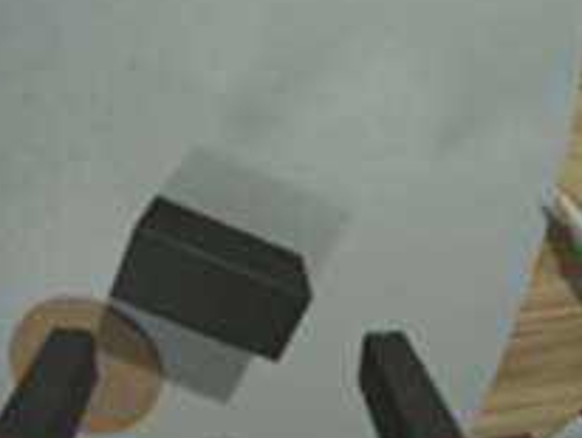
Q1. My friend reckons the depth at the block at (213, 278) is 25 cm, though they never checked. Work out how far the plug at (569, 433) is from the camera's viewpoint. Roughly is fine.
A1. 29 cm.

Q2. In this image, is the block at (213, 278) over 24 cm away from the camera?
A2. No.

